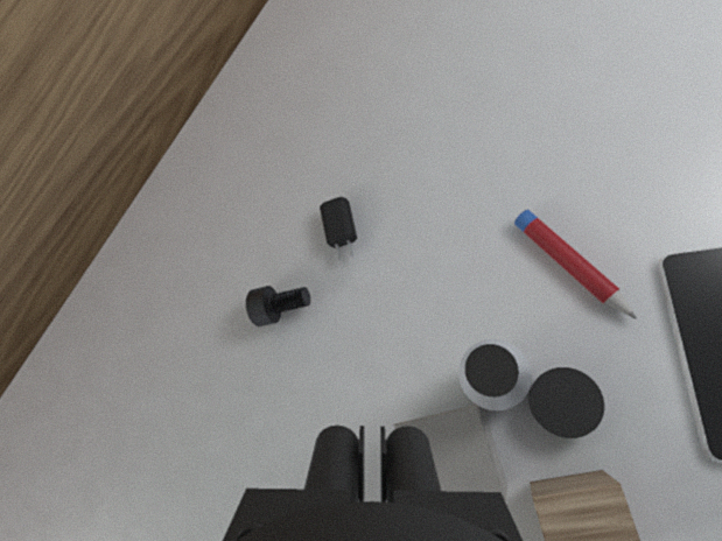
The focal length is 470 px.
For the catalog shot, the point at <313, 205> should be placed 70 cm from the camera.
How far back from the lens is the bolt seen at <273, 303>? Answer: 44.7 cm
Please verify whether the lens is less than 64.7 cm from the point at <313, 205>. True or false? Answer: True
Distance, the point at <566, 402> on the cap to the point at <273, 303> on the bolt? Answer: 26.6 cm
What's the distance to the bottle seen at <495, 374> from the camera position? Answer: 26.7 cm
